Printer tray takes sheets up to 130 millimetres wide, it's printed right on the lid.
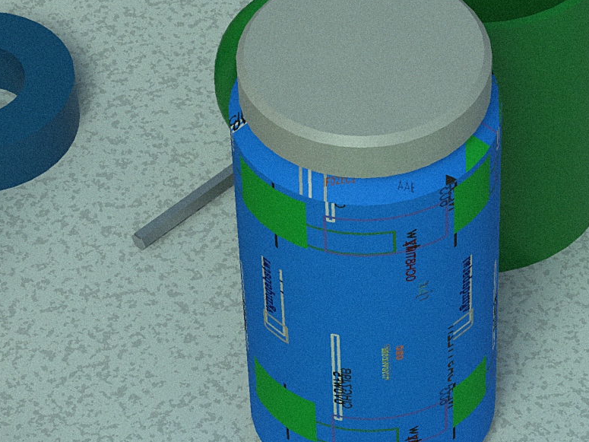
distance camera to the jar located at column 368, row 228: 747 millimetres
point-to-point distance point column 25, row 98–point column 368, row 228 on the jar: 209 millimetres
